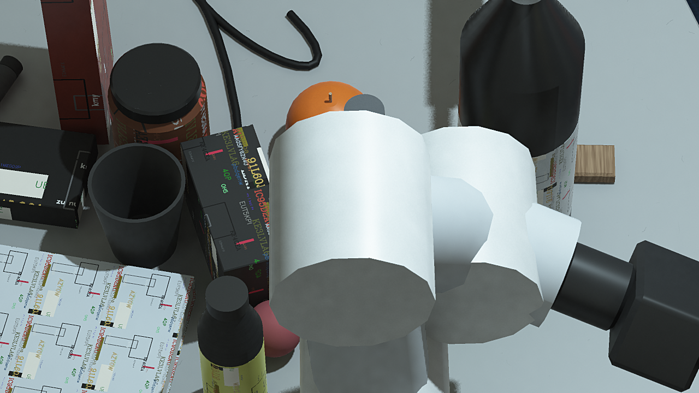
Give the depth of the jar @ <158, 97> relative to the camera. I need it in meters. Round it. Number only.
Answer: 2.2
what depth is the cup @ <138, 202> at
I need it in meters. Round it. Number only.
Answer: 2.2
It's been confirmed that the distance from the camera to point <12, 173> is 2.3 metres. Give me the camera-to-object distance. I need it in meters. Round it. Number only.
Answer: 2.3
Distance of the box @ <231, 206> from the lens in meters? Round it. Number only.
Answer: 2.2
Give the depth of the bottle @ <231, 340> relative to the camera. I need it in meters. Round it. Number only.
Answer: 2.1
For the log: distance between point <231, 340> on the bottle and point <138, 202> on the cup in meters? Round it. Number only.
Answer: 0.2
